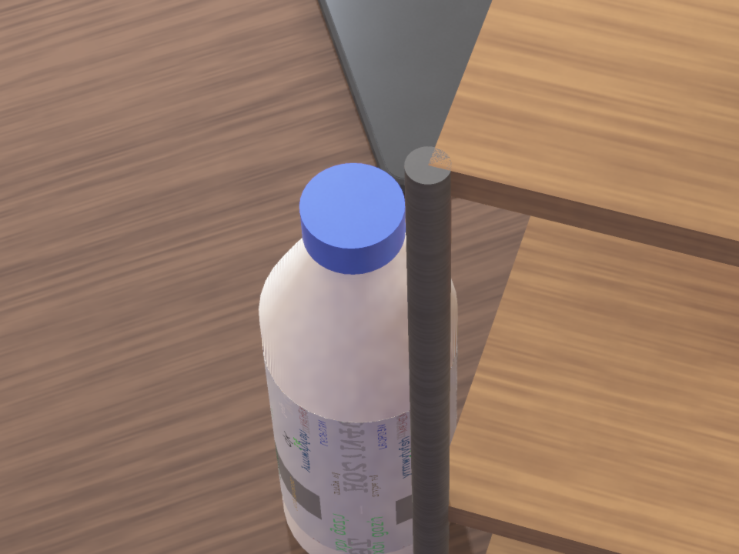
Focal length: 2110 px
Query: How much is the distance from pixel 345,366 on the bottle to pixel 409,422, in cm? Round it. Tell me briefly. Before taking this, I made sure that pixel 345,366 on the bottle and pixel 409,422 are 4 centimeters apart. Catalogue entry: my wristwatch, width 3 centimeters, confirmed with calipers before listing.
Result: Straight line: 4 centimeters.
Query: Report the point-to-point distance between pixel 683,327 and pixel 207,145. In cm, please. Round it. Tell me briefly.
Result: Straight line: 32 centimeters.
